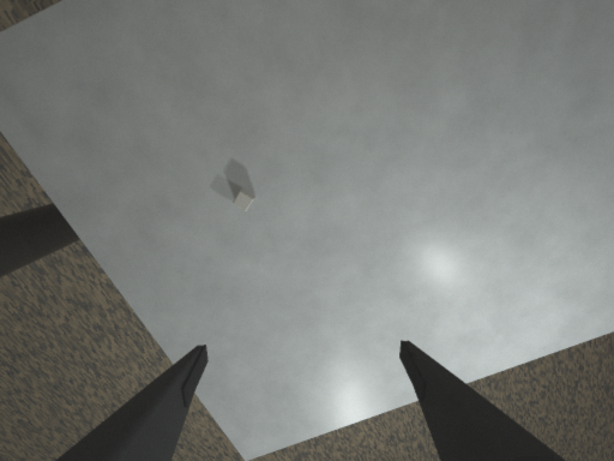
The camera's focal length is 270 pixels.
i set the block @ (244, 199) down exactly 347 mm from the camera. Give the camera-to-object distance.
347 mm
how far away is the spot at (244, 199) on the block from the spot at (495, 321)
~449 mm
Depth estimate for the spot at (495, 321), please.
~454 mm
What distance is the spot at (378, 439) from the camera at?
~1892 mm
